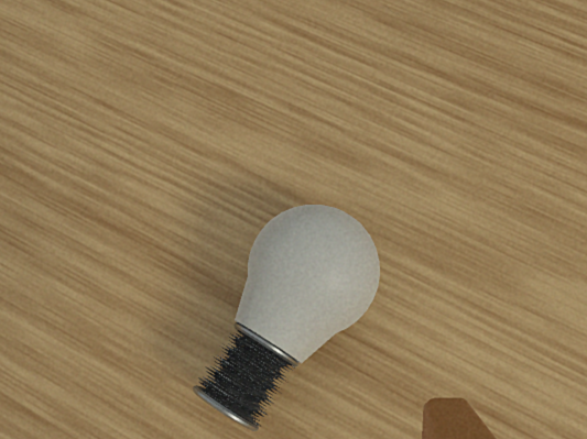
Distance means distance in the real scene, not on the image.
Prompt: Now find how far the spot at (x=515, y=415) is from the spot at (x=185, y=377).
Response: 11.5 centimetres

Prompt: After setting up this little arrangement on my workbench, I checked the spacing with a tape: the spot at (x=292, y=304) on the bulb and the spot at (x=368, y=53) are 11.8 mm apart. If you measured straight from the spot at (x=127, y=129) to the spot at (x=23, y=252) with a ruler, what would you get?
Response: 6.2 centimetres

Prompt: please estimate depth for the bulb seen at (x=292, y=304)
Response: 21.7 centimetres

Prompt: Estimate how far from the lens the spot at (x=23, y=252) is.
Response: 27.4 centimetres

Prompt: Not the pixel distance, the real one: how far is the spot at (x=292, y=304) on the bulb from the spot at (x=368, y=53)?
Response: About 11.8 centimetres, going by the photo. Is 11.8 mm a typo?

